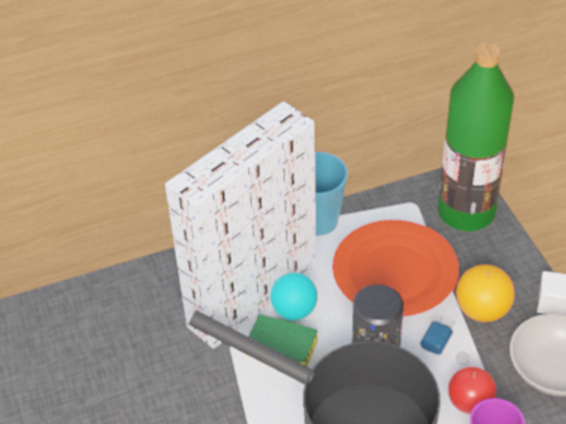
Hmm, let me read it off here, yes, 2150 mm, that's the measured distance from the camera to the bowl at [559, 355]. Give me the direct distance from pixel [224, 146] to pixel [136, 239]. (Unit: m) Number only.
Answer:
2.15
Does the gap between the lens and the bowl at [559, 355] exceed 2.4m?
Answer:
No
